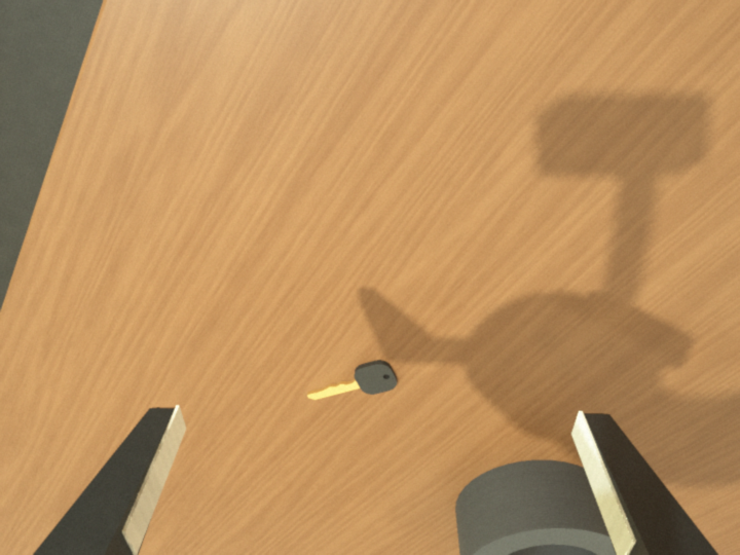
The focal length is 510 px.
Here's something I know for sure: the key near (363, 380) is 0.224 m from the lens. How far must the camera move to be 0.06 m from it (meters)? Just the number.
0.164

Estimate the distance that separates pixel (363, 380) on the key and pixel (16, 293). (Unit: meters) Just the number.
0.147

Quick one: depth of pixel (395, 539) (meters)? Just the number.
0.3

